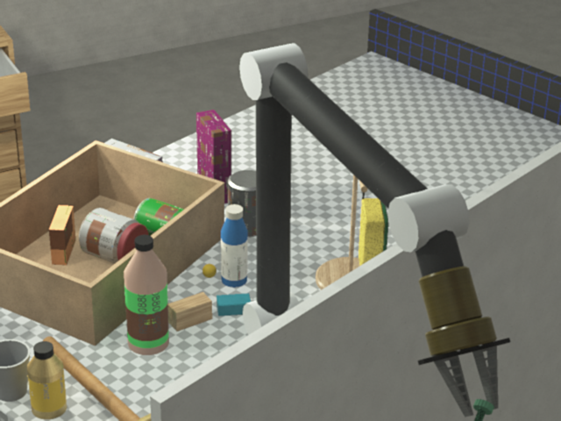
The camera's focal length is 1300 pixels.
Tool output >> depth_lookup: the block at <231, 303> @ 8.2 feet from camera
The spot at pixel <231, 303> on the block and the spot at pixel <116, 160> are 1.6 feet apart.
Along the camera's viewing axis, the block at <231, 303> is 8.2 feet out.
